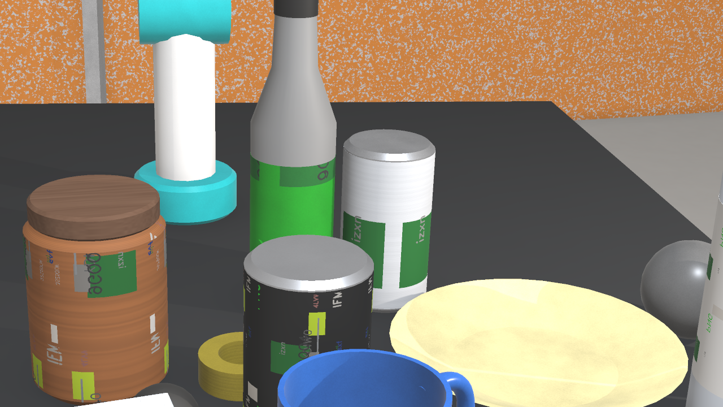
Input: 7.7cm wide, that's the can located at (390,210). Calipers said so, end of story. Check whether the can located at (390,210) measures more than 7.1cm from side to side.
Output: yes
